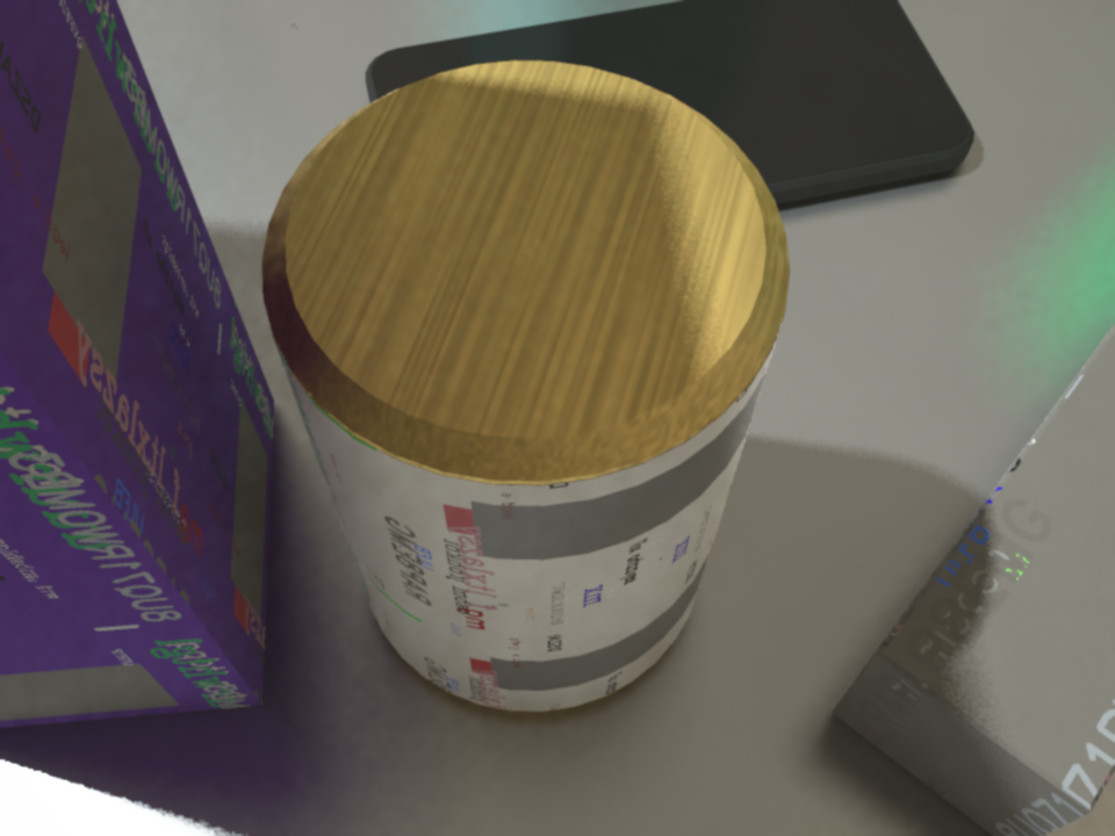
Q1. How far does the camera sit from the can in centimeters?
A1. The can is at a depth of 14.6 centimetres.

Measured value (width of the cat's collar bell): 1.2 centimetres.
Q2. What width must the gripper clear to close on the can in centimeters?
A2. For the can, the width is 7.2 centimetres.

